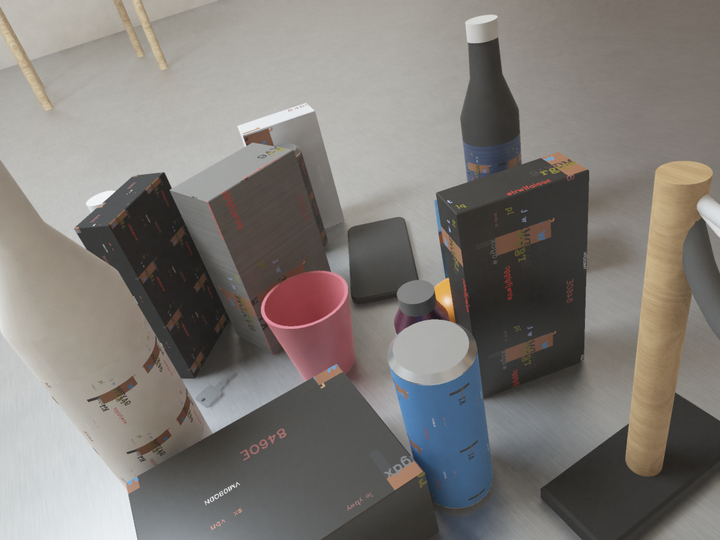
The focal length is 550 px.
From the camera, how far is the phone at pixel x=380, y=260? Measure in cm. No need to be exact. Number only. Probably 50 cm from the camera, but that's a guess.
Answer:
63
